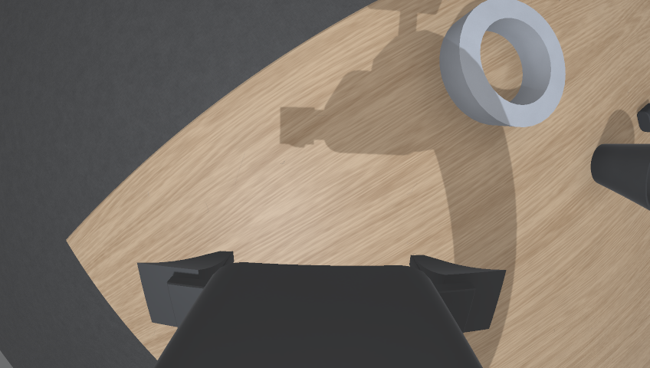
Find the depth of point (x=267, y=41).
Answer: 114 cm.
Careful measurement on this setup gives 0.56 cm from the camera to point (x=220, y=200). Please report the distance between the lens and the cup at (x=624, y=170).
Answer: 21.4 cm.
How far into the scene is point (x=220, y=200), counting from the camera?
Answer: About 29 cm, going by the photo. Is 0.56 cm a typo?
